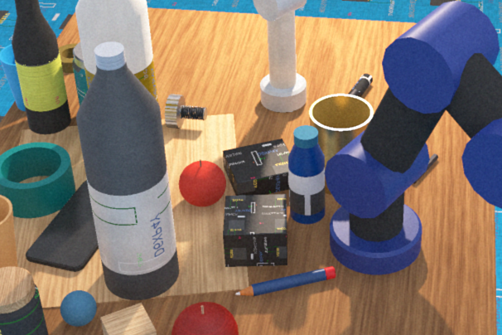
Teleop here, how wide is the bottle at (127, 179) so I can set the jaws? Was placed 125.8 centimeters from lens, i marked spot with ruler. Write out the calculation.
Distance ≈ 125.8 cm (your figure)
Opposite edges: (86, 177), (166, 164)
Apparent size = √((166 - 86)² + (177 - 164)²) = 81 px
Focal length ≈ 1020 px
Real size = distance × apparent size / focal length = 125.8 × 81 / 1020 = 10.0 cm
